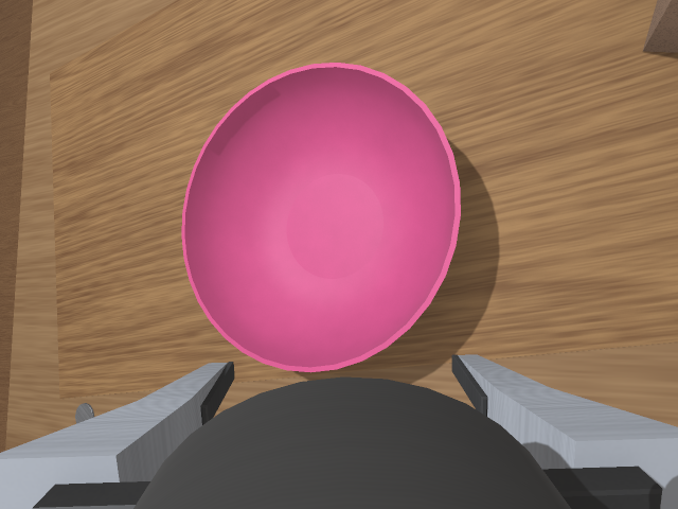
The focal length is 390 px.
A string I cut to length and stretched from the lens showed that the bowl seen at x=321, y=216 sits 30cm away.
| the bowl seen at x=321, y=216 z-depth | 30cm |
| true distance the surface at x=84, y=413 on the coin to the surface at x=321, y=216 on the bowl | 31cm |
